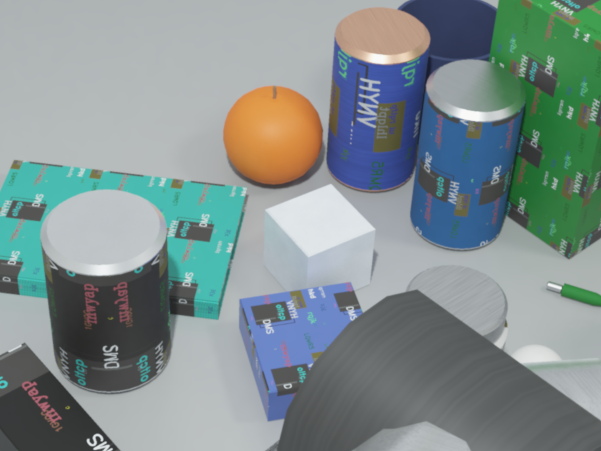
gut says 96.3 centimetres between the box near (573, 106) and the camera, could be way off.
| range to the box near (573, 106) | 90.3 centimetres |
